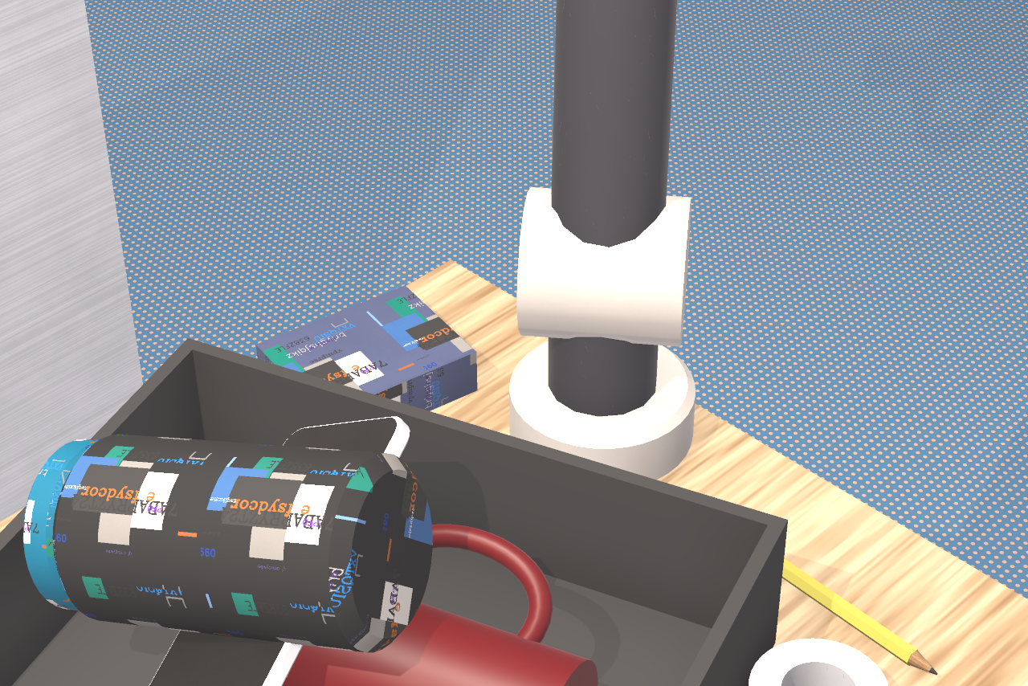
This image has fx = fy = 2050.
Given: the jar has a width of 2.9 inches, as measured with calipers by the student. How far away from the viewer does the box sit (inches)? About 40.1 inches
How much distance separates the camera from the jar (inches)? About 30 inches
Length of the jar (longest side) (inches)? About 6.4 inches
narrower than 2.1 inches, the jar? No
